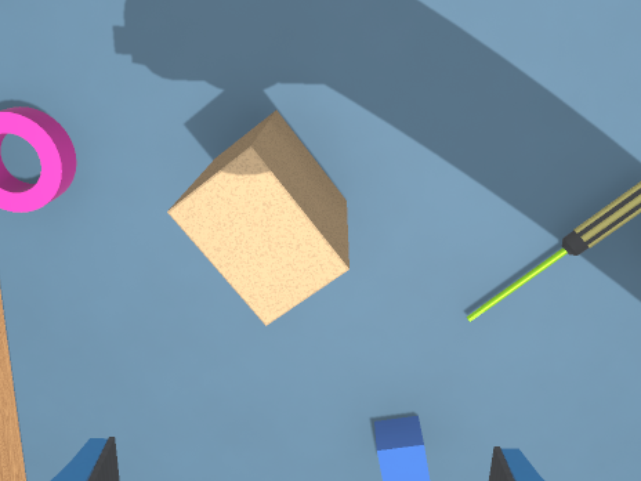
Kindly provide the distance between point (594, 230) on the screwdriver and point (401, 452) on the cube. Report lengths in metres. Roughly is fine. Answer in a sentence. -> A straight line from point (594, 230) on the screwdriver to point (401, 452) on the cube would be 0.17 metres long.
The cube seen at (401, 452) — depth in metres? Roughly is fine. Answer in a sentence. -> Seen from the camera, the cube seen at (401, 452) lies at a depth of 0.36 metres.
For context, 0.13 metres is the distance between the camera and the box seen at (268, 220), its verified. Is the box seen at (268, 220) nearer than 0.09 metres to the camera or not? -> no
